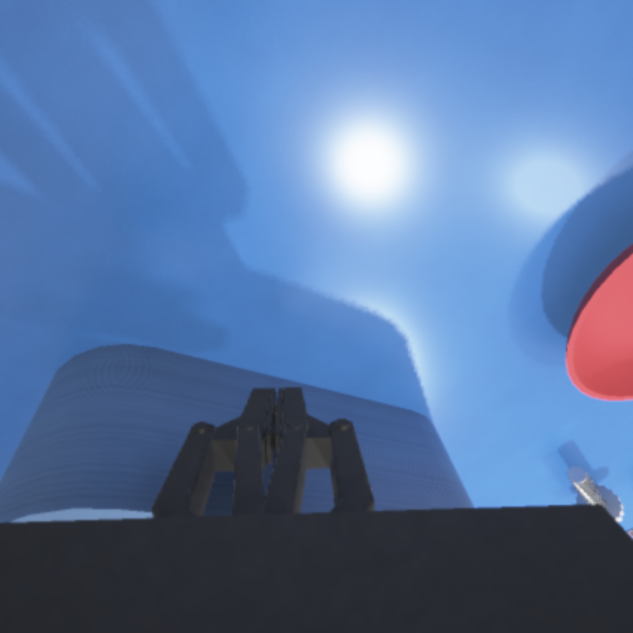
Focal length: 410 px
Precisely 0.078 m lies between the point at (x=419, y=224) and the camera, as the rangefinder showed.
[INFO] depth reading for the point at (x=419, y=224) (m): 0.078
